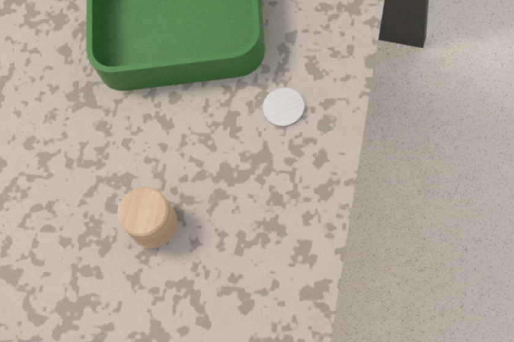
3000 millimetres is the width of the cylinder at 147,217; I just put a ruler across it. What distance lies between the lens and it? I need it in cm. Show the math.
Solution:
3000 millimetres can't be right, so I'll go by the picture.
Real size ~ 3.4 cm
Opposite edges: (127, 193), (168, 240)
Size in pixels = sqrt((168 - 127)**2 + (240 - 193)**2) = 62 px
Focal length ~ 900 px
Distance from the camera = focal length * real size / size in pixels = 900 * 3.4 / 62 = 49.4 cm
